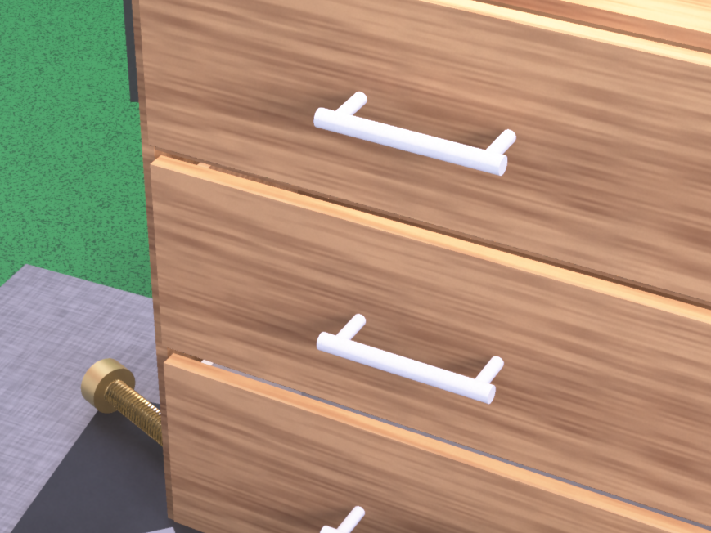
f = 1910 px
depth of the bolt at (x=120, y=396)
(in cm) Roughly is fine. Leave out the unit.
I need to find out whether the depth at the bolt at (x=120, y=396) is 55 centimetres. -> 142
